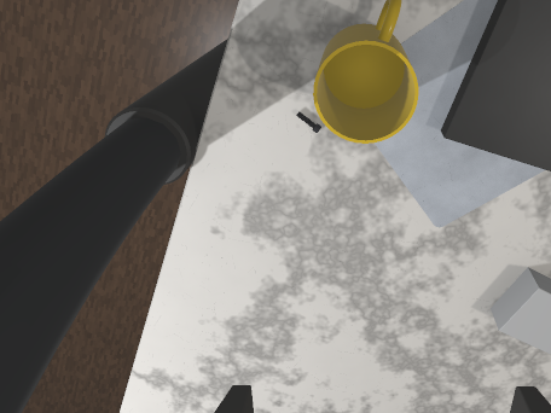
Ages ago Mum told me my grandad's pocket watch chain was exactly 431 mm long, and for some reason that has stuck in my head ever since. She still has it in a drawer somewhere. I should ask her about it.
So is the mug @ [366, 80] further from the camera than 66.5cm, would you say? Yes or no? no
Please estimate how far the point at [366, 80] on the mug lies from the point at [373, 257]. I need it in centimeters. I get 22.3cm.
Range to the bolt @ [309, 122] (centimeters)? 47.5cm or so.
